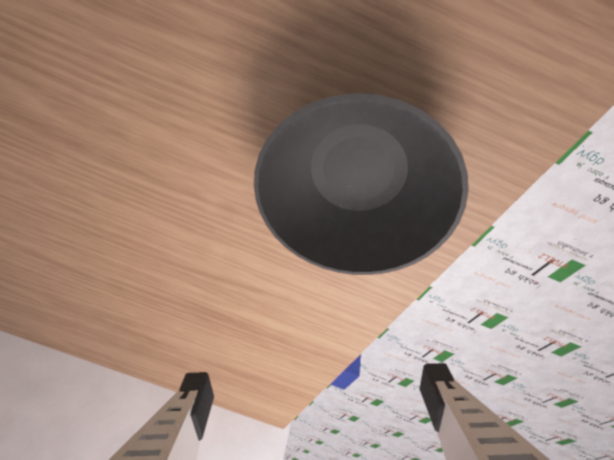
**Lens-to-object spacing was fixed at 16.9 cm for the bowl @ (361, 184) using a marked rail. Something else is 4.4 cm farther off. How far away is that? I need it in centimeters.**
21.3 cm.

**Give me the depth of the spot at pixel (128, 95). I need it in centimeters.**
16.6 cm.

